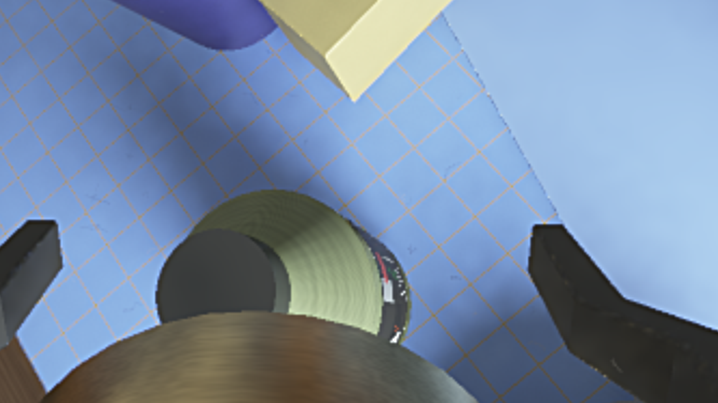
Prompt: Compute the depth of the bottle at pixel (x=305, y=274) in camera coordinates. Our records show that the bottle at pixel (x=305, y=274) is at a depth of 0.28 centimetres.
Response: I think there's been a mix-up: it looks like 18.4 centimetres, not 0.28 centimetres.

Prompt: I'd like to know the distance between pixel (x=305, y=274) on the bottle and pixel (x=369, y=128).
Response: 13.2 centimetres.

